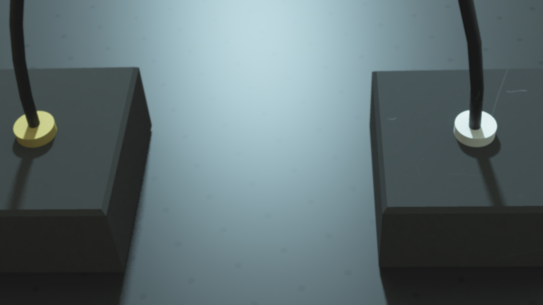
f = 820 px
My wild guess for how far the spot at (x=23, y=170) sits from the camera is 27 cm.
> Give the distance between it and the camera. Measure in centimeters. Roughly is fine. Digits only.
35
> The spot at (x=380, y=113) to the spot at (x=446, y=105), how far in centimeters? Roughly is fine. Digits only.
3
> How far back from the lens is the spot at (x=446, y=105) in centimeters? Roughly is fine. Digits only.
37
